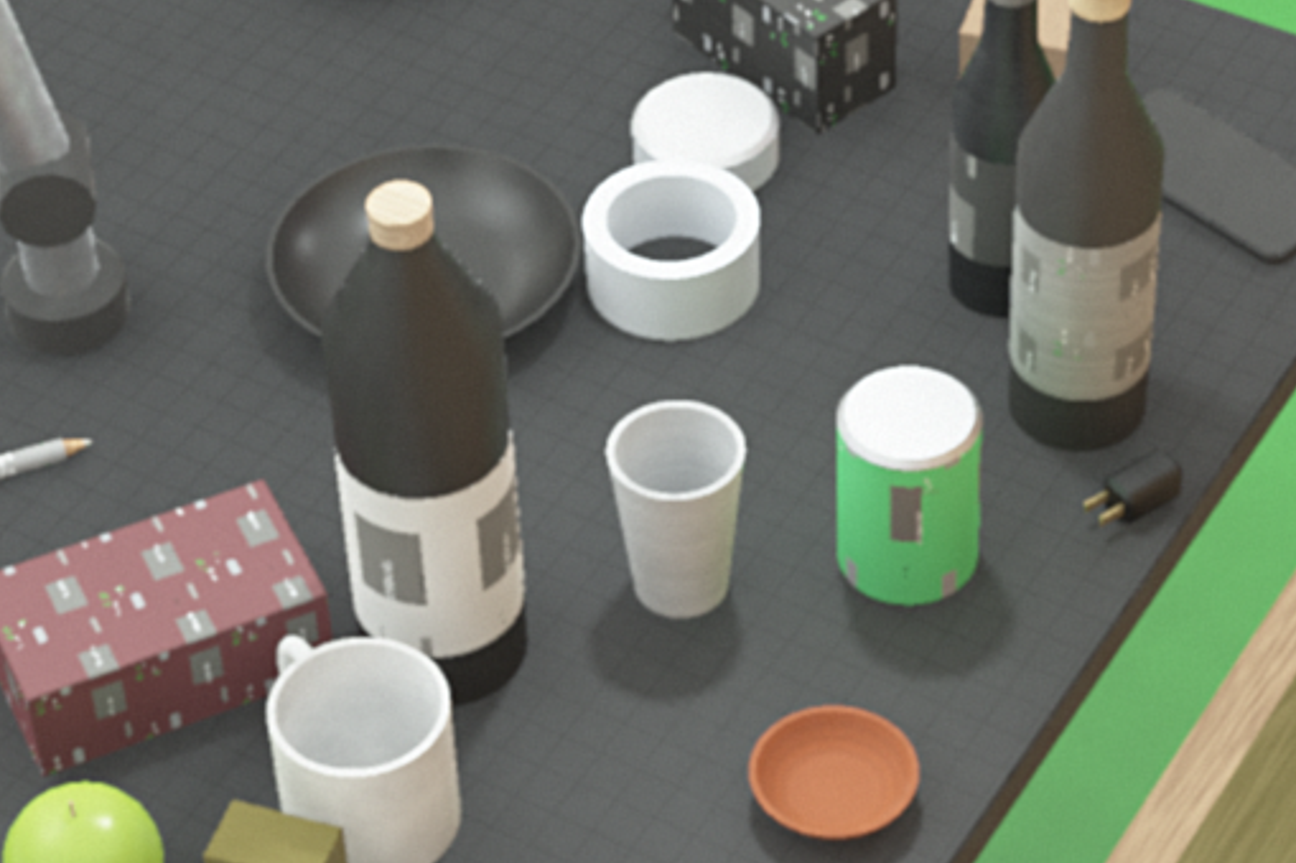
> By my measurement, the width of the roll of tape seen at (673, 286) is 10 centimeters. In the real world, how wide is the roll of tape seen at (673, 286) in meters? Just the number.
0.1
